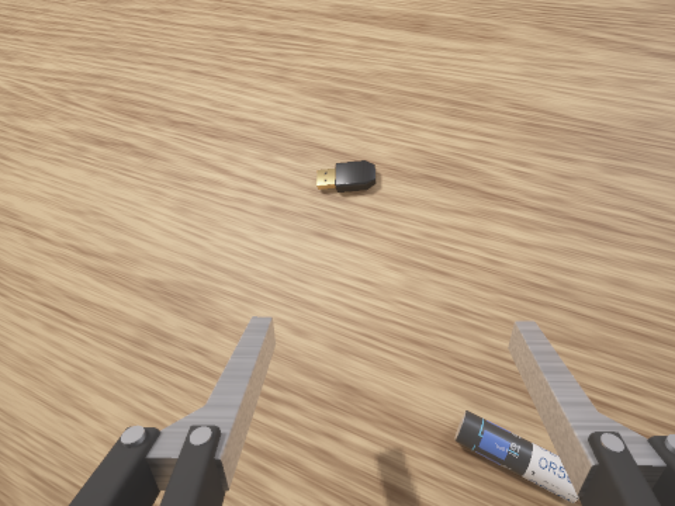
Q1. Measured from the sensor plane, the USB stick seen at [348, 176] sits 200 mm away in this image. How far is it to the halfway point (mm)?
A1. 100 mm

